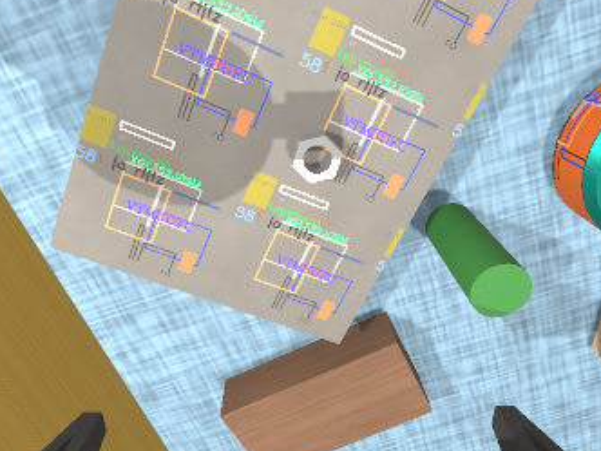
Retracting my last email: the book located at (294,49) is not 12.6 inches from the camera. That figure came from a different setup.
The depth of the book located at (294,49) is 7.5 inches.
